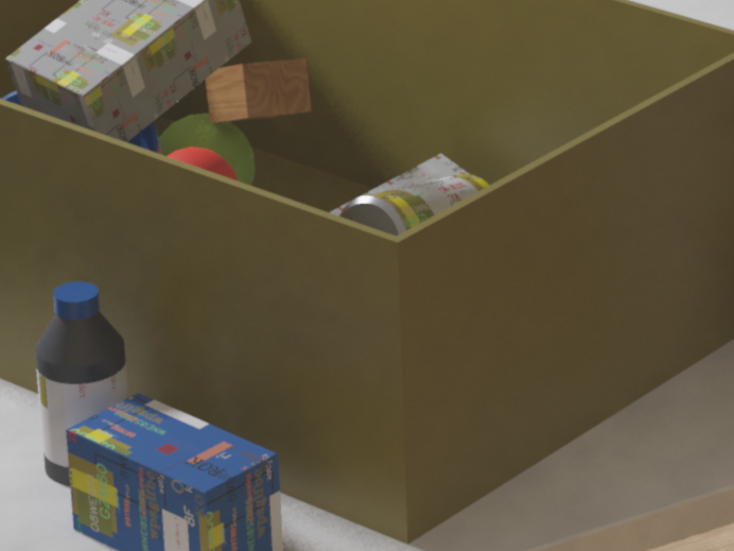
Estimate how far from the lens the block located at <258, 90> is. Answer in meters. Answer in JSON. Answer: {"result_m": 2.9}
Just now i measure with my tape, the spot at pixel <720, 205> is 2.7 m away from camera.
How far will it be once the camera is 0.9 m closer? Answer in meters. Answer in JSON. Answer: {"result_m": 1.8}
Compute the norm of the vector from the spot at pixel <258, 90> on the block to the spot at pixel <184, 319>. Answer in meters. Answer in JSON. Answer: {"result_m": 0.3}
